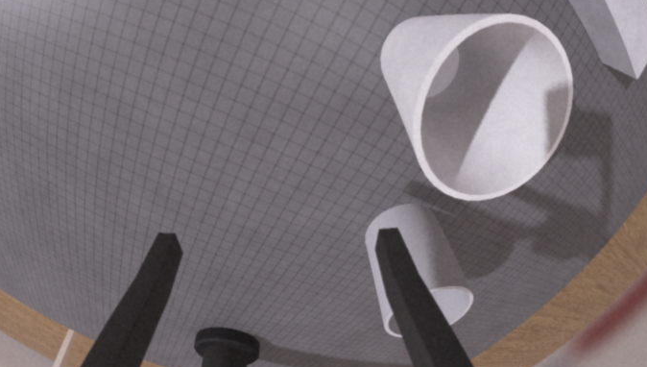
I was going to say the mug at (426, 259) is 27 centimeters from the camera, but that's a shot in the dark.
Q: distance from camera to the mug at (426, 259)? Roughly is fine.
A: 21 centimeters.
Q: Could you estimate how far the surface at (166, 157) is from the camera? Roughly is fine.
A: 22 centimeters.
